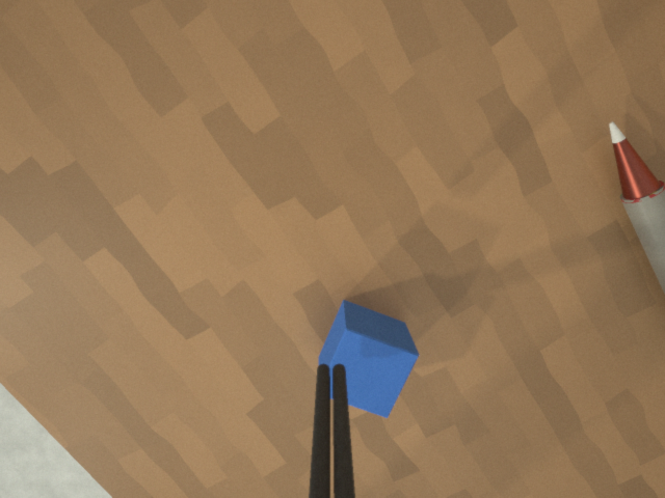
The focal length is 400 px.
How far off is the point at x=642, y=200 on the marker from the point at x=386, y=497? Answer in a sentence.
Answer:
They're about 0.181 m apart.
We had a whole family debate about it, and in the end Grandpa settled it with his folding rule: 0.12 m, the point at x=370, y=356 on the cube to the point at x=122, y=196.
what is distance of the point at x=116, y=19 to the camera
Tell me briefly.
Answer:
0.149 m.
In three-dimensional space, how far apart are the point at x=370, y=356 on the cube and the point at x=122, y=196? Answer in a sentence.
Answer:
I get 0.12 m.
